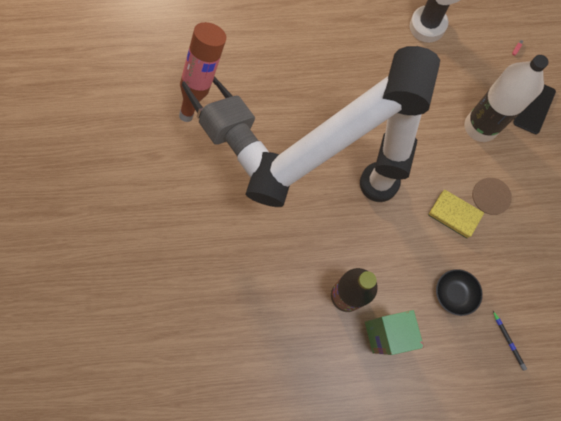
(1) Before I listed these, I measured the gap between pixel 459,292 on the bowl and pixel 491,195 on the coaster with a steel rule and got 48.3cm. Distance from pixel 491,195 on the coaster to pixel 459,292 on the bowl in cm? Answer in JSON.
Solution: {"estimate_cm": 48.3}
